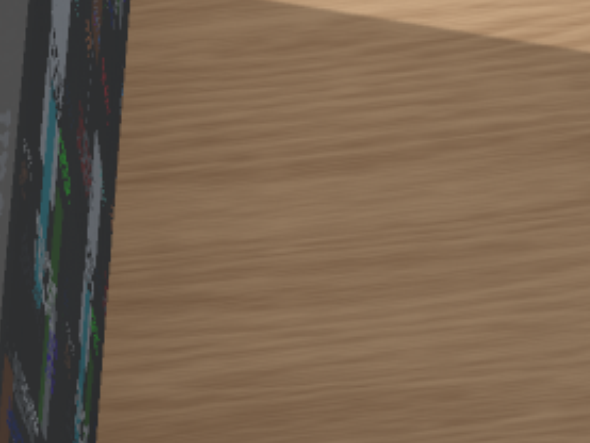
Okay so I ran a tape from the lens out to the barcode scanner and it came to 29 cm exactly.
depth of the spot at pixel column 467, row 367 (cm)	48
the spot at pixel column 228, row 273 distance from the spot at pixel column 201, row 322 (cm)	1
